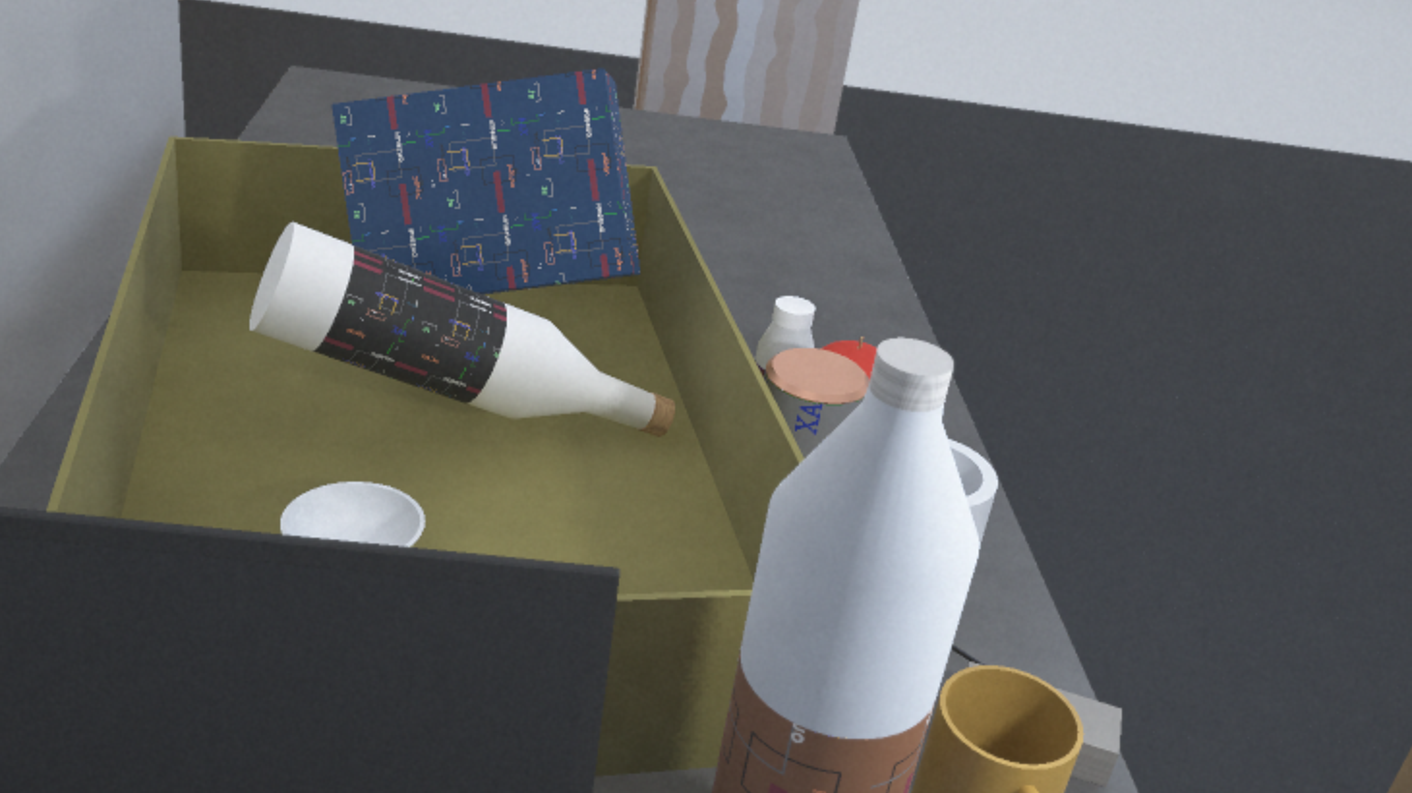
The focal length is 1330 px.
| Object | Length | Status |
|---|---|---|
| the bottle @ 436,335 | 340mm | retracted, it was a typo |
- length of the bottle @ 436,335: 305mm
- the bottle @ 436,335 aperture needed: 73mm
